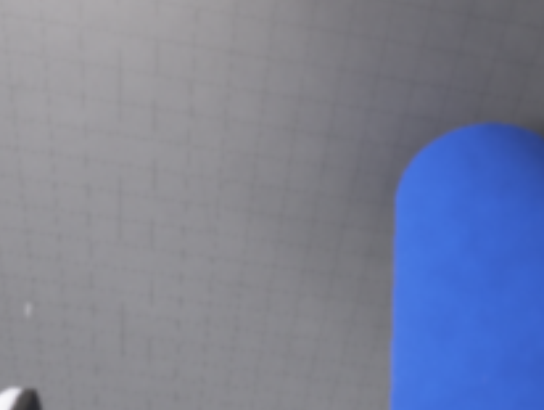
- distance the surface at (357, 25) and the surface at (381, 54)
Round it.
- 1 cm
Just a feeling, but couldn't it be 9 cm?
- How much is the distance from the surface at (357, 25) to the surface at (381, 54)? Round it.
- 1 cm
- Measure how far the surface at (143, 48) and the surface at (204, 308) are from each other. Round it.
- 9 cm
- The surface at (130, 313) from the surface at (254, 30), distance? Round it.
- 11 cm
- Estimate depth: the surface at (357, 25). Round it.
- 15 cm
